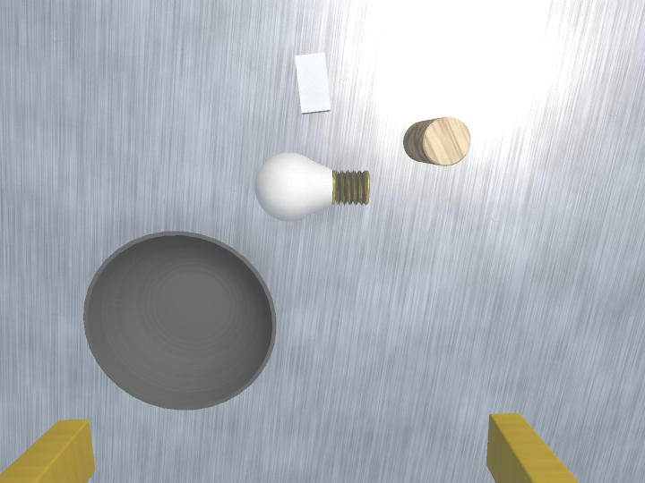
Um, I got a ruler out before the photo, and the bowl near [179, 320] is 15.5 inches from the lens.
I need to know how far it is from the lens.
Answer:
15.5 inches
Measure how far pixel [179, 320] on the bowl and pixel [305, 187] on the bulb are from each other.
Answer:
6.6 inches
